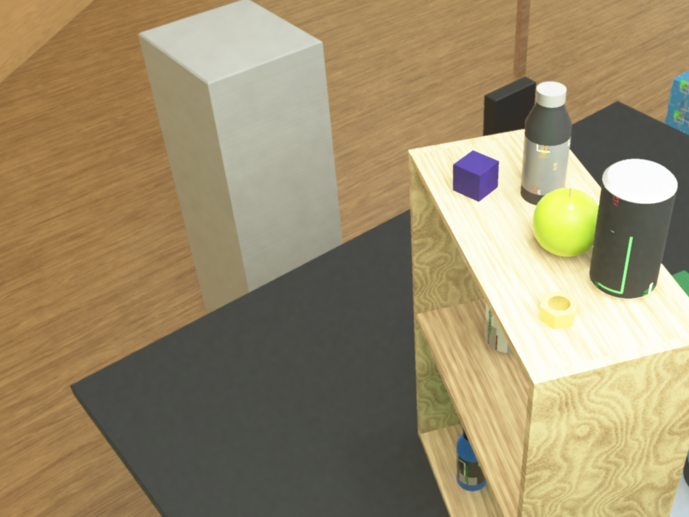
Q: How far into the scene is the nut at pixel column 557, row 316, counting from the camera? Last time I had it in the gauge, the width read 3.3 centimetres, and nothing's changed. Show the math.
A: Real span: about 3.3 cm (as stated)
Endpoints: (540, 307), (576, 312)
Apparent span = sqrt((576 - 540)^2 + (312 - 307)^2) = 36 px
Focal length: about 860 px
Distance from the camera = focal length * real span / apparent span = 860 * 3.3 / 36 = 78.8 cm
